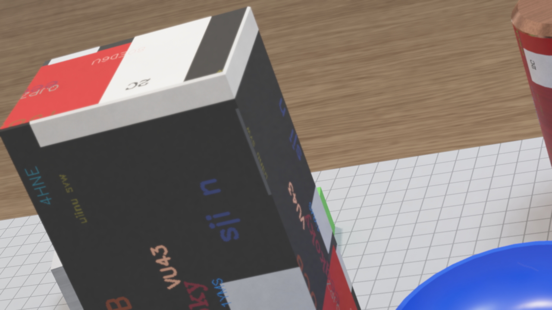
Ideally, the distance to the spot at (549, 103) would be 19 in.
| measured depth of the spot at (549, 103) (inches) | 22.9 |
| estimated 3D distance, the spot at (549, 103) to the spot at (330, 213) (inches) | 6 |
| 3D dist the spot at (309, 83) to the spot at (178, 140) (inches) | 100.1 |
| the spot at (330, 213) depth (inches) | 27.2 |
